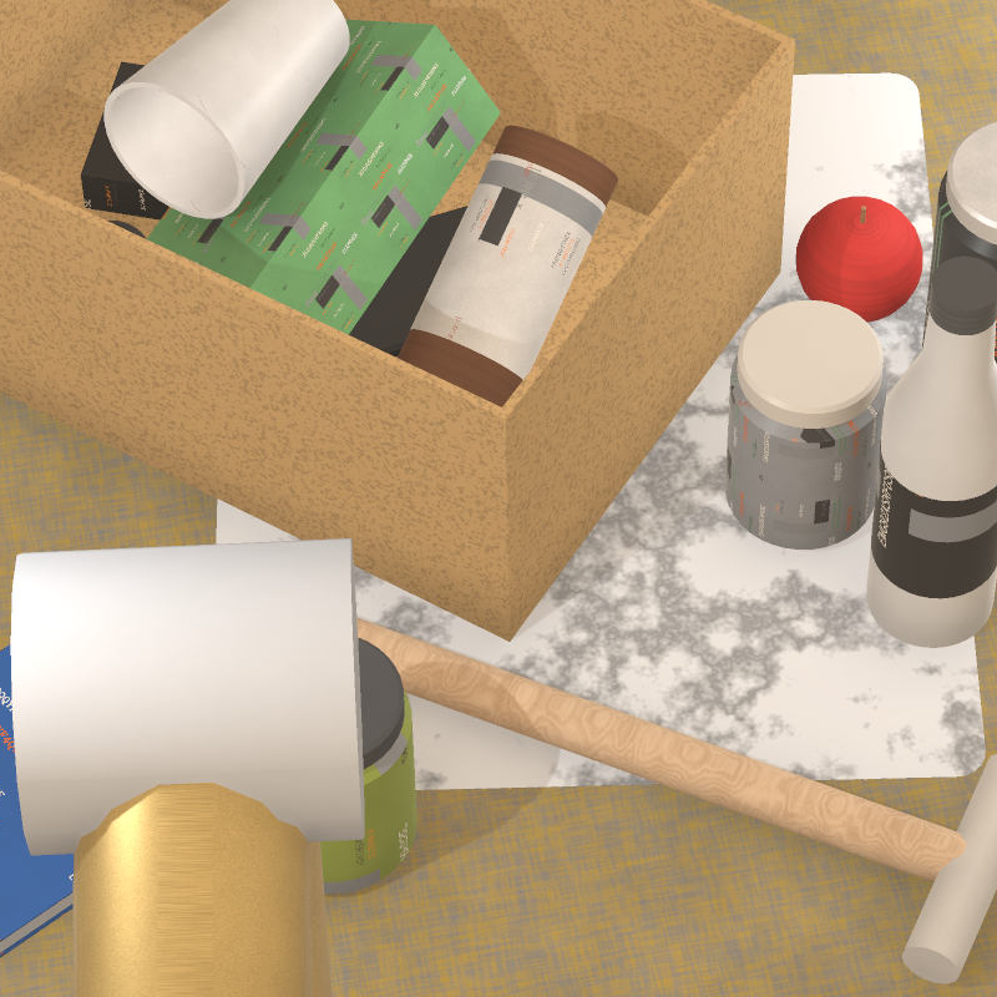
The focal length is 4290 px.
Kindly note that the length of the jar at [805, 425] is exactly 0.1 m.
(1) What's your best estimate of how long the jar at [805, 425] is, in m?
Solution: 0.1 m
